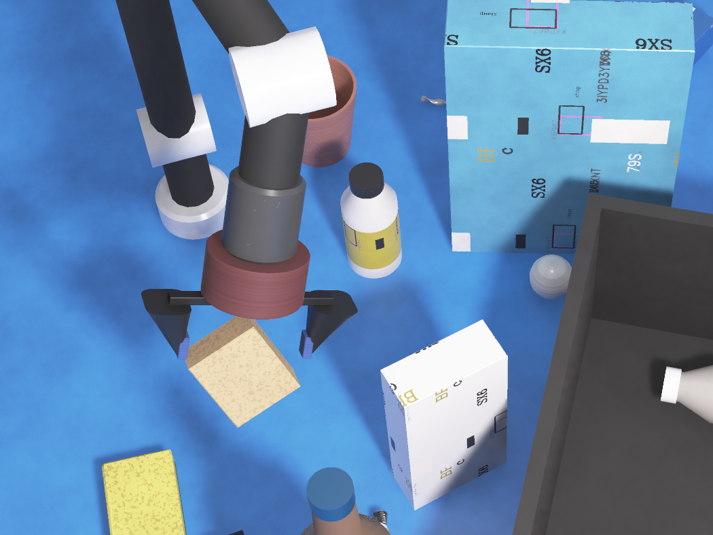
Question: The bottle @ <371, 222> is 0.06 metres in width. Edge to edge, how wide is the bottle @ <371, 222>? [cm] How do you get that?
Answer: Real span ≈ 6.0 cm (as stated)
No estimate is needed, so the answer is 6.0 cm.
